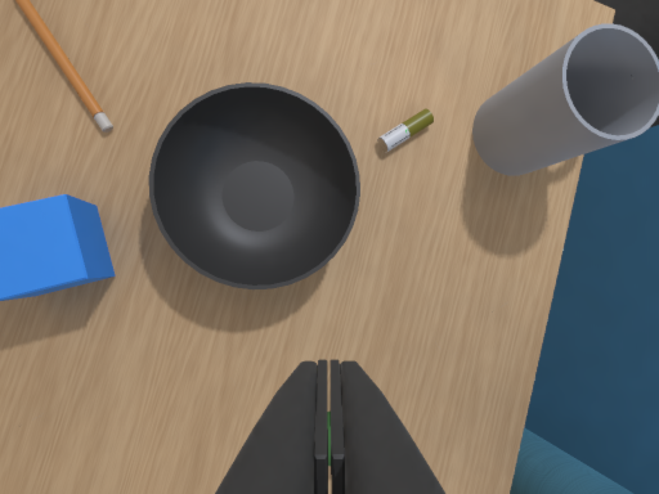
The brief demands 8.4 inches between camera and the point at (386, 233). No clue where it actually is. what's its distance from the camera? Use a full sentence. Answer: The distance between the lens and the point at (386, 233) is 14.2 inches.
